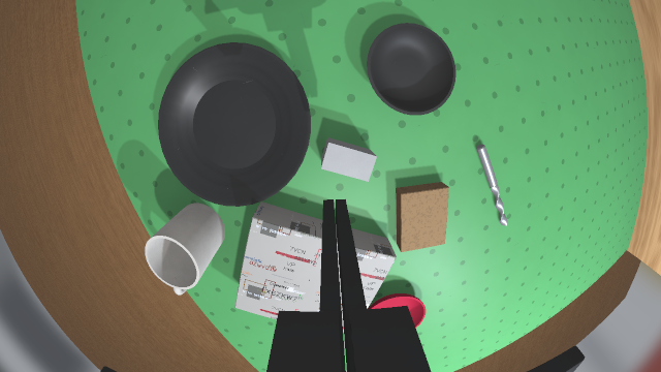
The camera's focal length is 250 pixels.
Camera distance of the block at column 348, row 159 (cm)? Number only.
23.2

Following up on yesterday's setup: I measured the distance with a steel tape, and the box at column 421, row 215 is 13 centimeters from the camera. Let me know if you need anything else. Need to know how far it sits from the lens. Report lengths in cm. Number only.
13

